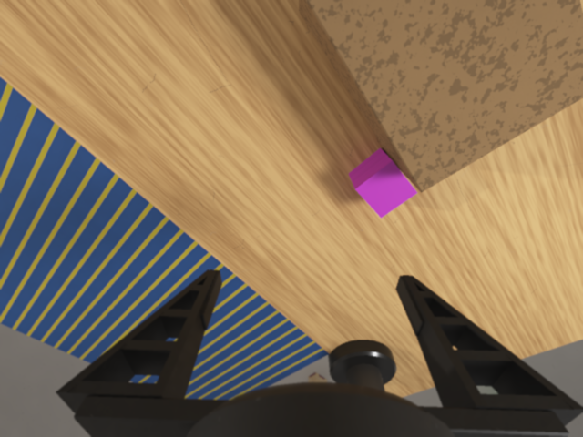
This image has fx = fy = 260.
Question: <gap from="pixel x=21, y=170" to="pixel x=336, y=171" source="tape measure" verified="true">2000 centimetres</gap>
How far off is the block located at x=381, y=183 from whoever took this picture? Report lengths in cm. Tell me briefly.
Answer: Depth: 19.9 centimetres.

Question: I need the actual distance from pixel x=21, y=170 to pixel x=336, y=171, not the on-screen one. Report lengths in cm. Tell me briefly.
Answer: About 28.9 centimetres, going by the photo. Is 2000 centimetres a typo?

